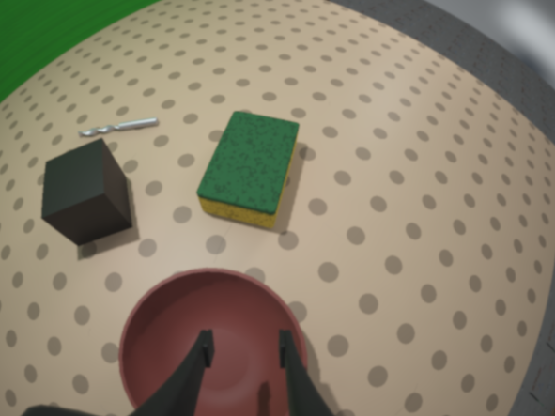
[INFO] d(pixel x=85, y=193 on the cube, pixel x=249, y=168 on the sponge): 14.1 cm
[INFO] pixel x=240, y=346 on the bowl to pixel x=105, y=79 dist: 42.2 cm
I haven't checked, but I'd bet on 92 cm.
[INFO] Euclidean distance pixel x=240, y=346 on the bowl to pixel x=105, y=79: 42.2 cm
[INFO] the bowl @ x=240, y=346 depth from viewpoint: 20.6 cm
